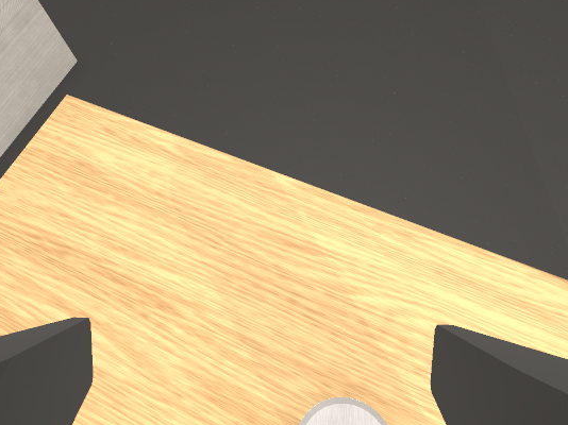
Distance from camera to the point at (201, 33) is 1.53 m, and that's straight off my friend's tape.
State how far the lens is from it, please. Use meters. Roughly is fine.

1.53 m.

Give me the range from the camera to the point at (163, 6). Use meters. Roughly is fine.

1.6 m.

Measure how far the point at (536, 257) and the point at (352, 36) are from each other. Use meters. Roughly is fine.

0.86 m.

